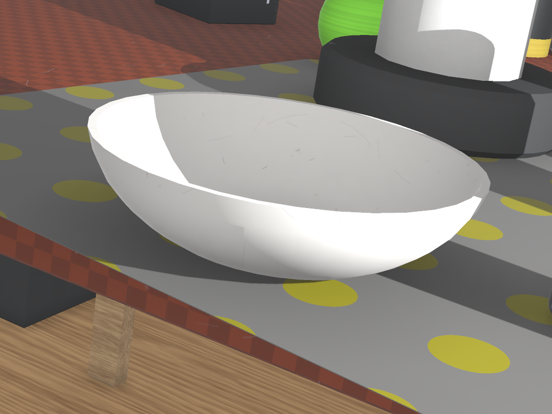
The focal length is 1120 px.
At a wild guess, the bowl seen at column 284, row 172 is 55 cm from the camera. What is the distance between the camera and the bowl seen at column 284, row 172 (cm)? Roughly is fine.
46 cm

